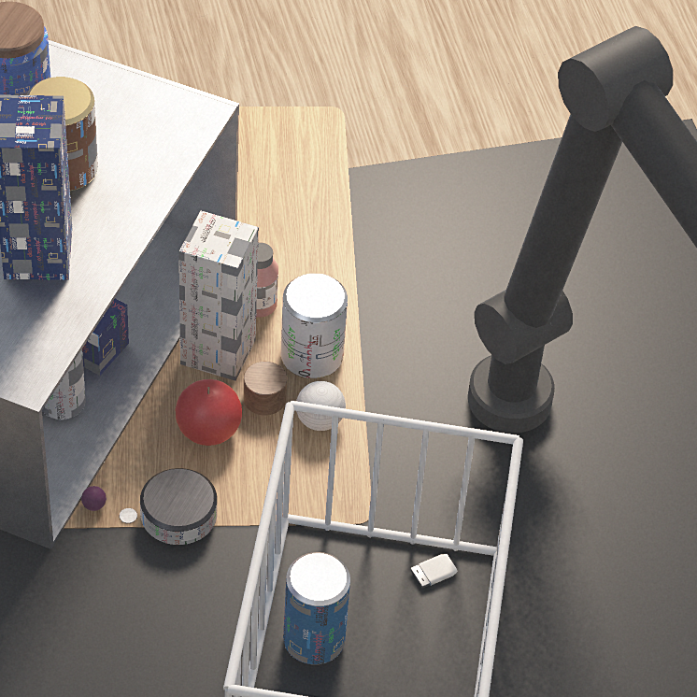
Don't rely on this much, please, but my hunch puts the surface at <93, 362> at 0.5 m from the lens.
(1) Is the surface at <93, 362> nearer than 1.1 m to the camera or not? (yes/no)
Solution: no
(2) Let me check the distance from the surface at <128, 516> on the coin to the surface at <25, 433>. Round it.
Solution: roughly 0.2 m
